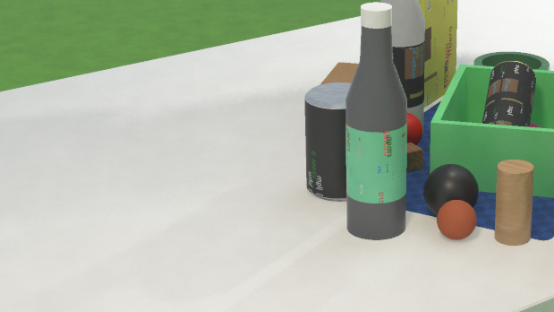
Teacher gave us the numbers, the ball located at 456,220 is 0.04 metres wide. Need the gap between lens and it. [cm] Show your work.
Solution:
Actual size ≈ 4.0 cm (from the question)
Edge pixels: (437, 220), (476, 220)
Size in pixels = 476 - 437 = 39 px
Focal length ≈ 1350 px
Depth = focal length · actual size / size in pixels = 1350 · 4.0 / 39 = 138.5 cm
